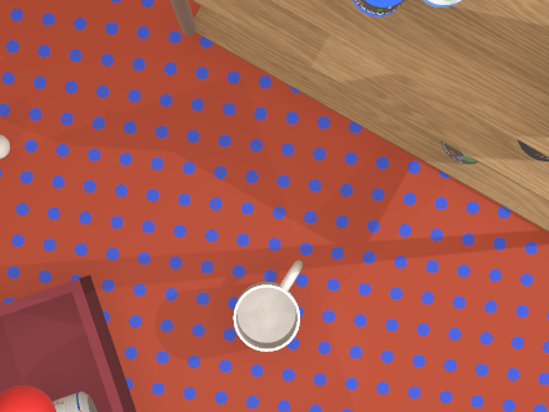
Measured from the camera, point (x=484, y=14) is 126 cm away.
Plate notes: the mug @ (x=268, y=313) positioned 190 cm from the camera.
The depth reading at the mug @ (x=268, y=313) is 190 cm.
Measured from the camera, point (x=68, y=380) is 190 cm away.
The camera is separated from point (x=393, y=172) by 191 cm.
